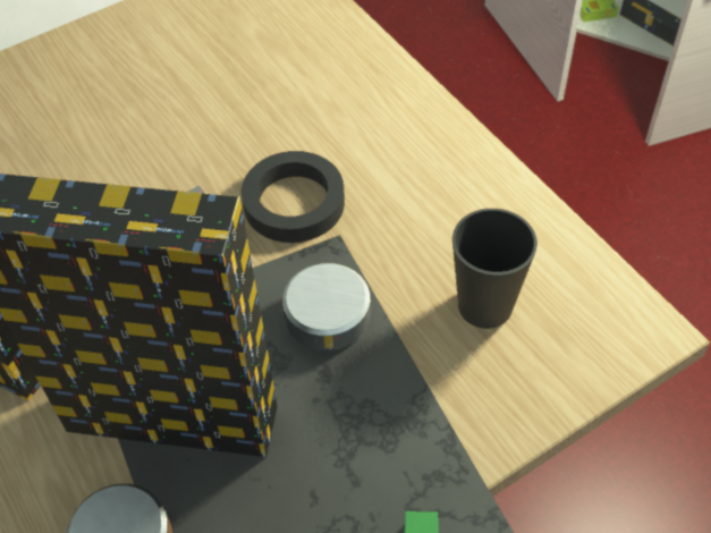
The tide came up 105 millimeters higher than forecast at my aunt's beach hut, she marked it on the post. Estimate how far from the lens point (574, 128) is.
Around 2163 millimeters
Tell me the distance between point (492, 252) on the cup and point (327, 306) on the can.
Around 171 millimeters
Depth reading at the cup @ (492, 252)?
Around 982 millimeters
